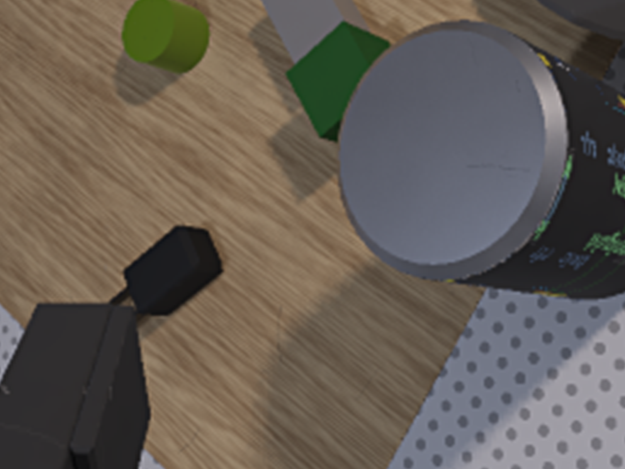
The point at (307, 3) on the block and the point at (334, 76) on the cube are 4.5 centimetres apart.
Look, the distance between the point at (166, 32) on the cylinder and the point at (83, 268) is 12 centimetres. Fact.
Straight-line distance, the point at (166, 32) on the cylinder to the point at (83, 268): 12 centimetres.
